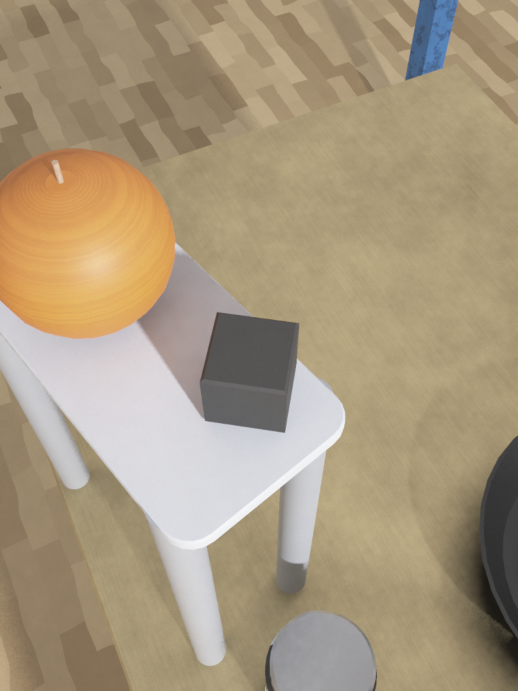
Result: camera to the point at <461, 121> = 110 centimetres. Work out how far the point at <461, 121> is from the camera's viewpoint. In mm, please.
1100 mm

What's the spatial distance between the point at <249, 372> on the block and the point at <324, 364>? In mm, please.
486 mm

